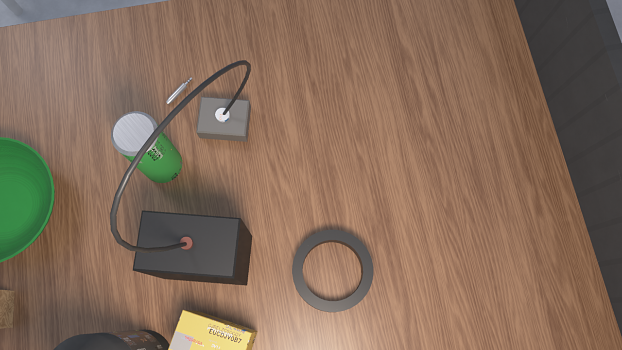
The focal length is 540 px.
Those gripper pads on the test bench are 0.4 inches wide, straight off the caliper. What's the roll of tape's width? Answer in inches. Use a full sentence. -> The width of the roll of tape is 4 inches.
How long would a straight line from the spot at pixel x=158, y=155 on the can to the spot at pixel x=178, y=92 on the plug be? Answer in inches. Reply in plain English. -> Straight-line distance, the spot at pixel x=158, y=155 on the can to the spot at pixel x=178, y=92 on the plug: 5.9 inches.
